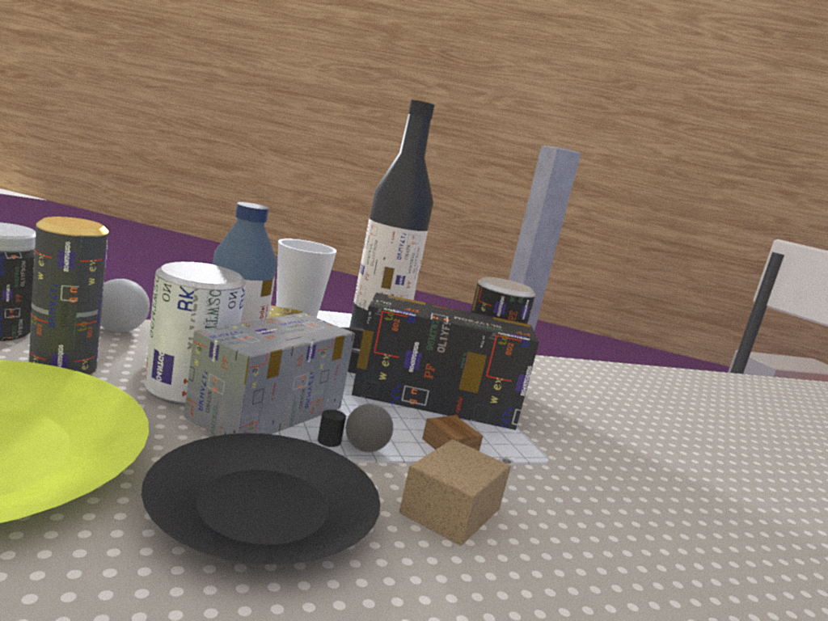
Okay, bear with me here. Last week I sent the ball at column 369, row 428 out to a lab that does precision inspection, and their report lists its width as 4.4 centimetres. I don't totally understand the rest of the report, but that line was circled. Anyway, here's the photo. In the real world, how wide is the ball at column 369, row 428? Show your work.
Actual size ≈ 4.4 cm (from the question)
So the width is 4.4 cm.
